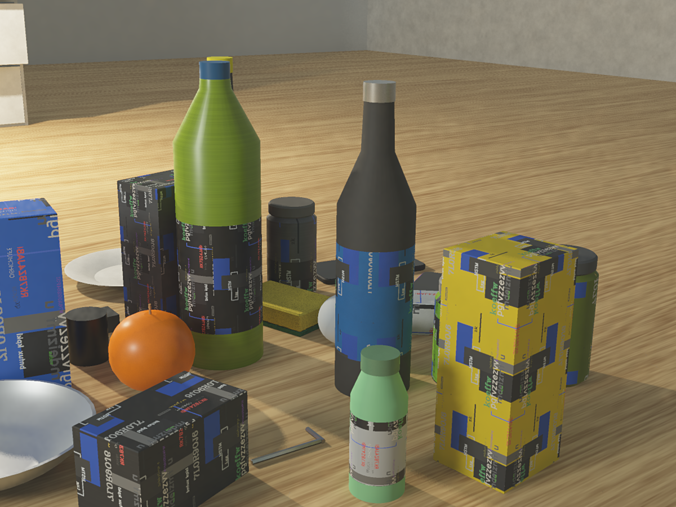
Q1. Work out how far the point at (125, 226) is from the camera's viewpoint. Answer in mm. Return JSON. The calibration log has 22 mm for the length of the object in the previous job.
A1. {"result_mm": 955}

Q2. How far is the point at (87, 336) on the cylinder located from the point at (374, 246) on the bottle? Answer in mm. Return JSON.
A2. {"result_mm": 324}

